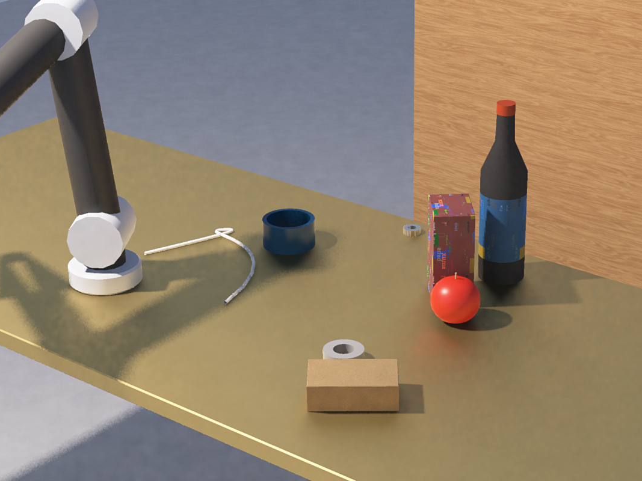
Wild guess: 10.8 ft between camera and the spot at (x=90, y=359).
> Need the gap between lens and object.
About 7.9 ft
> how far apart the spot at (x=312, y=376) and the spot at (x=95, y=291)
About 1.6 ft
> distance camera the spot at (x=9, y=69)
About 7.7 ft
